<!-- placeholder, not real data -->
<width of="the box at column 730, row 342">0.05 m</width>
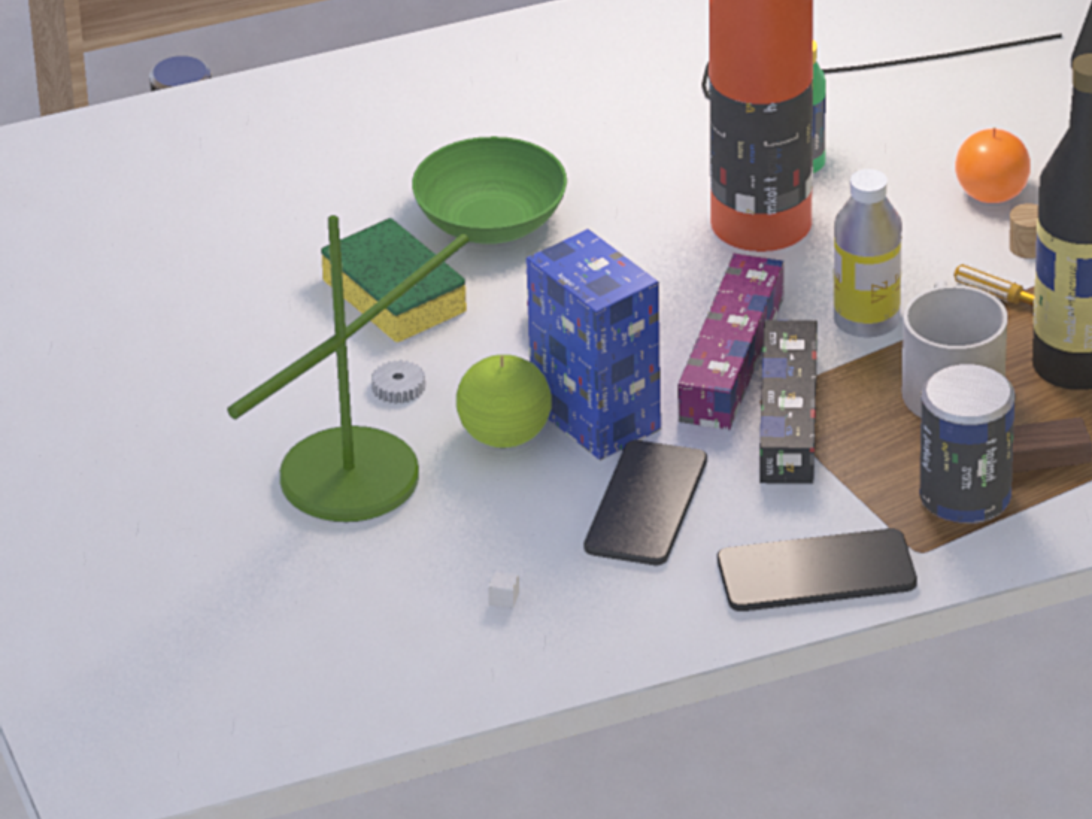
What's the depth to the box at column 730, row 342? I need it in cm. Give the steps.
Physical size ≈ 5.3 cm
Opposite edges: (701, 329), (761, 353)
Size in pixels = √((761 − 701)² + (353 − 329)²) = 65 px
Focal length ≈ 5180 px
Distance from the camera = focal length × physical size / size in pixels = 5180 × 5.3 / 65 = 422.4 cm
